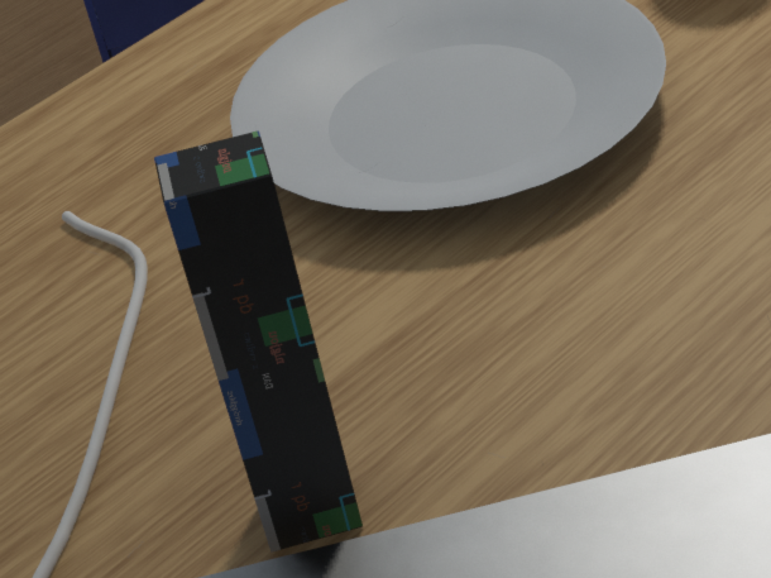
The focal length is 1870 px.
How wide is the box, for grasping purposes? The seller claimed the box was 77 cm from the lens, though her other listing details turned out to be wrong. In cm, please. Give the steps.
Depth: about 77.2 cm
Endpoints: (210, 355), (312, 328)
Size in pixels = sqrt((312 - 210)^2 + (355 - 328)^2) = 106 px
Physical size = depth * size in pixels / focal length = 77.2 * 106 / 1870 = 4.4 cm
